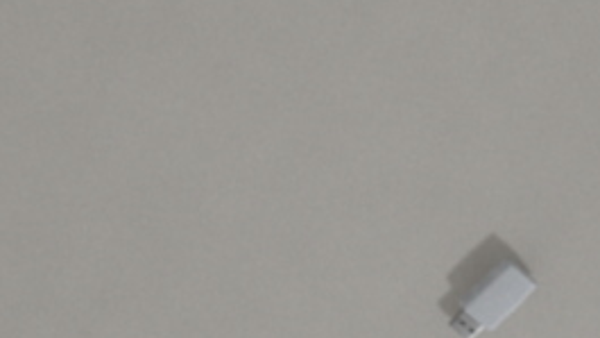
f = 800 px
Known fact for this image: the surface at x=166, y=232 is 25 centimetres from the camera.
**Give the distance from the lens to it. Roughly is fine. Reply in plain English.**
The distance from the camera to the surface at x=166, y=232 is 25 centimetres.

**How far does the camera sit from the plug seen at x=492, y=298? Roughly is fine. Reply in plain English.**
Along the camera's viewing axis, the plug seen at x=492, y=298 is 24 centimetres out.

